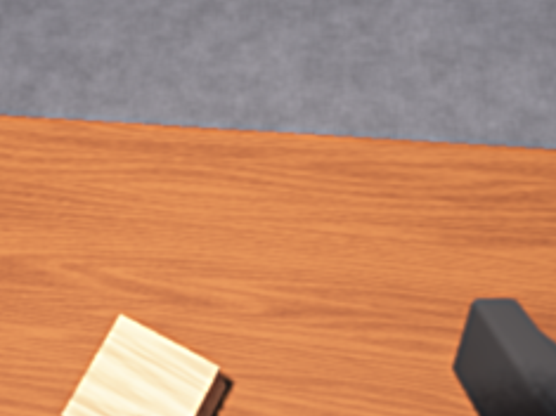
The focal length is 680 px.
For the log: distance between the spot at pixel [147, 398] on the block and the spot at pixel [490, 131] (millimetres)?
1149 mm
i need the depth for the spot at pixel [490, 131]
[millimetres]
1357 mm
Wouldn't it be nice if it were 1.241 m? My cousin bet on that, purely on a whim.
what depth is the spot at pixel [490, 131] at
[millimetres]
1357 mm
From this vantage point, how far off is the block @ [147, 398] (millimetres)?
324 mm
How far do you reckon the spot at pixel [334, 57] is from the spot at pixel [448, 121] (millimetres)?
254 mm
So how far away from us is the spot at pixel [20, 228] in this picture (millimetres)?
420 mm
